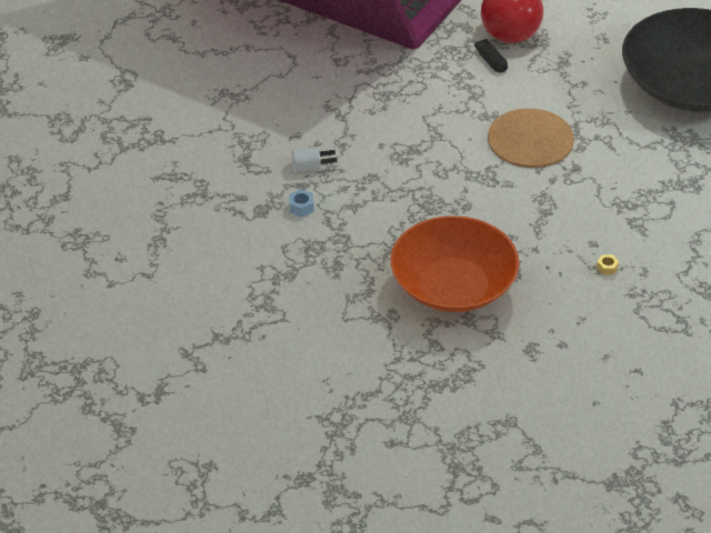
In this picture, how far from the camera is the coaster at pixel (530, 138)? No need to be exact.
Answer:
About 2.1 m.
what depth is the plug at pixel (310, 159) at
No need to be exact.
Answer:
About 2 m.
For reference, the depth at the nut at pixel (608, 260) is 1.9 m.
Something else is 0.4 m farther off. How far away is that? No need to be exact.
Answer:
2.3 m.
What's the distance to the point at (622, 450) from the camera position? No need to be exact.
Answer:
About 1.7 m.
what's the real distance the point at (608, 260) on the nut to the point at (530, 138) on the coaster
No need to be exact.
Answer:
About 0.2 m.
